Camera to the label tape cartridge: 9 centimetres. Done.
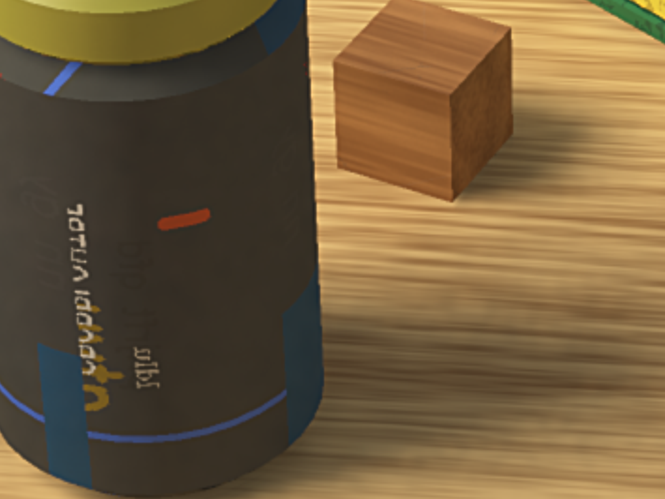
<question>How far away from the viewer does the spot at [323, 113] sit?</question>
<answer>roughly 101 centimetres</answer>
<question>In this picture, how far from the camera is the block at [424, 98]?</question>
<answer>roughly 97 centimetres</answer>
